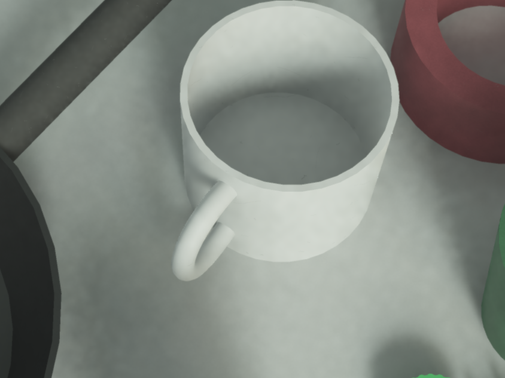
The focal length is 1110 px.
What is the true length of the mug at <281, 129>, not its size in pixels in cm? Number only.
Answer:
11.9
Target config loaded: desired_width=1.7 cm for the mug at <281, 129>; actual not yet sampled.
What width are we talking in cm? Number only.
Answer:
8.4
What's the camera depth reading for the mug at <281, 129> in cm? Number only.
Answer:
53.6
